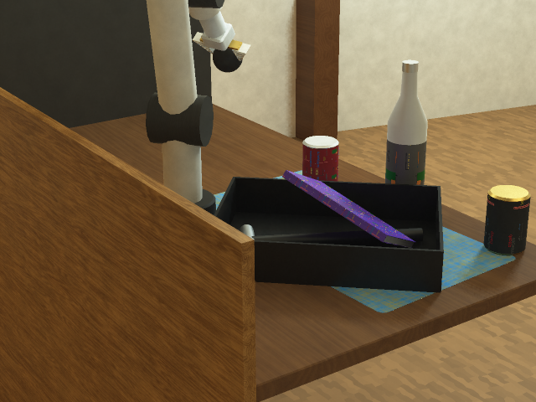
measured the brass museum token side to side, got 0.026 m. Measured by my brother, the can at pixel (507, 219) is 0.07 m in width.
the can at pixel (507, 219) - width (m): 0.07
